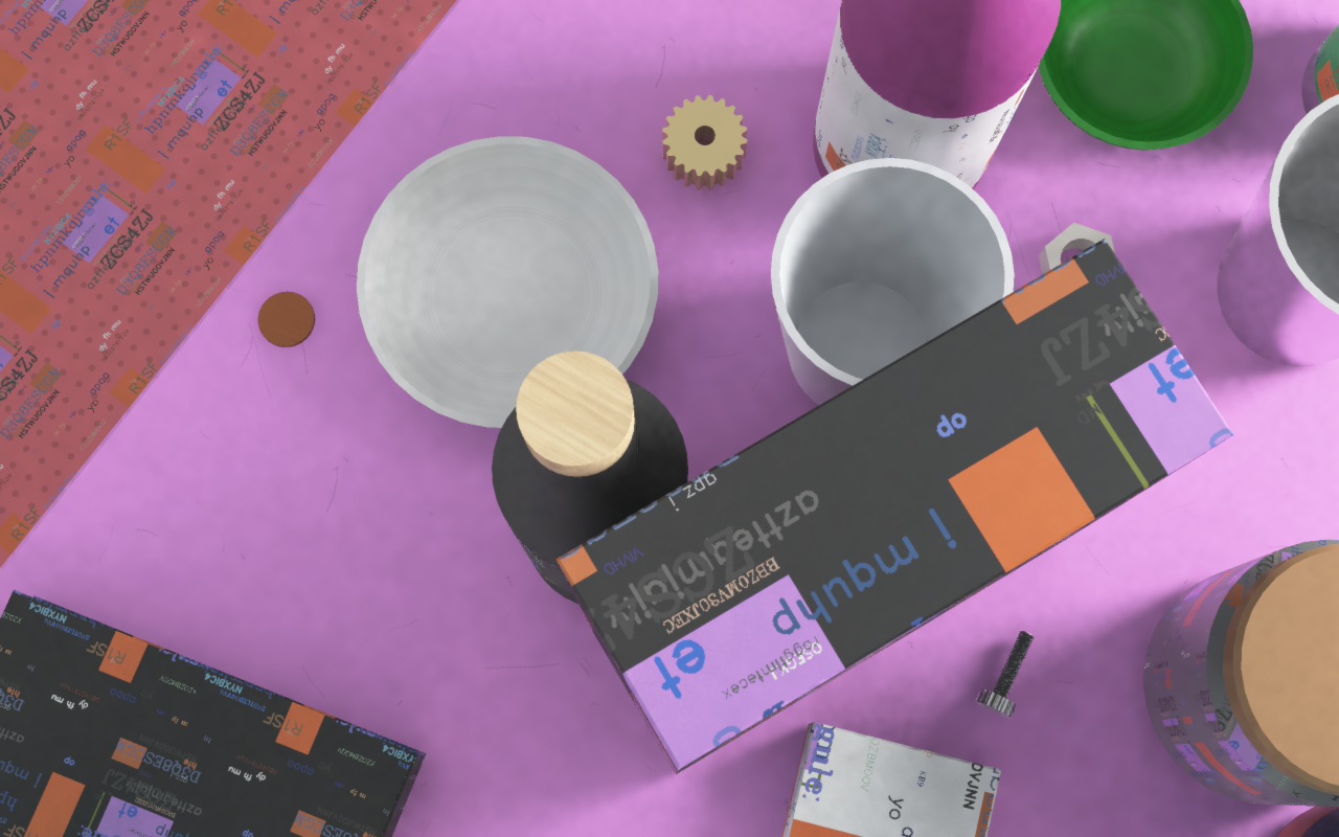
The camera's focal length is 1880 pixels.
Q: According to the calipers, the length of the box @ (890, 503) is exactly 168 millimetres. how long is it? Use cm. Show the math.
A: True size ≈ 16.8 cm (given)
Answer: 16.8 cm
